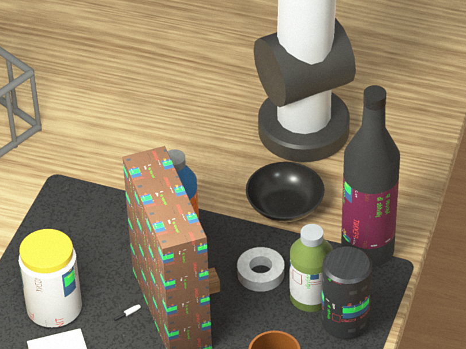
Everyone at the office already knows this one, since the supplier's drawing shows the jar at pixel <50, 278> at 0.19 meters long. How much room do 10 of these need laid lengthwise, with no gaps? That comes to 1.9 meters.
